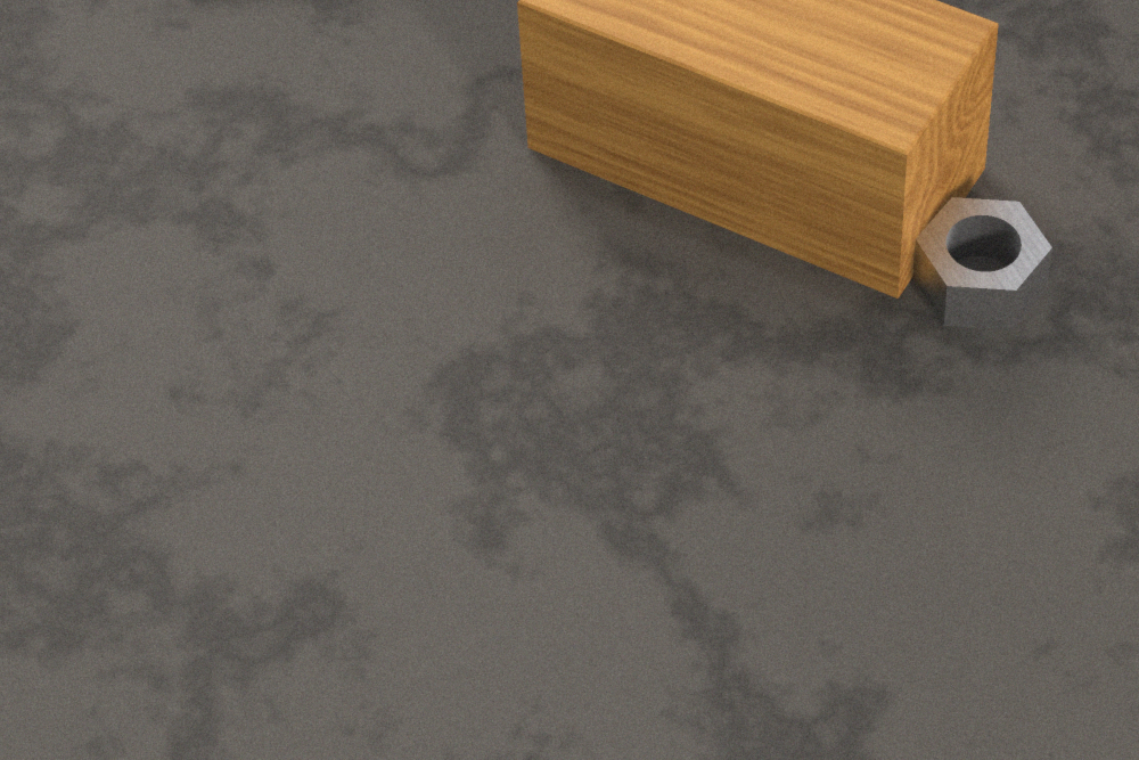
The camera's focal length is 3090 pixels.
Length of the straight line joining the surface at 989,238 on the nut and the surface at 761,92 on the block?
Approx. 2.6 inches.
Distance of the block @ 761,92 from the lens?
Approx. 25.7 inches.
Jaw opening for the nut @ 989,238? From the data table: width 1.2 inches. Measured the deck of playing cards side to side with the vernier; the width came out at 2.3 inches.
1.2 inches.
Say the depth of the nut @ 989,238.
Approx. 27.9 inches.
